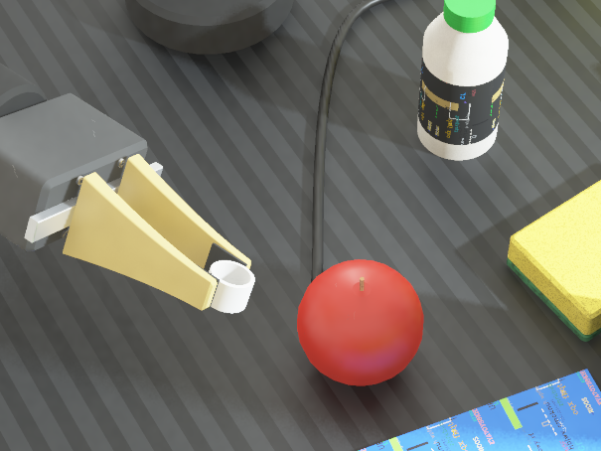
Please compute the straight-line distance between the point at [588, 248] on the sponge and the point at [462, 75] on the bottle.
~127 mm
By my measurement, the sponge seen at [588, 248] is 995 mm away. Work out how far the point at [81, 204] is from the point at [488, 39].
~276 mm
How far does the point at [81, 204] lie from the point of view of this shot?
~868 mm
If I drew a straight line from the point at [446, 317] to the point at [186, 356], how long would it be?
~154 mm
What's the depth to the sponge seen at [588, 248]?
995 mm
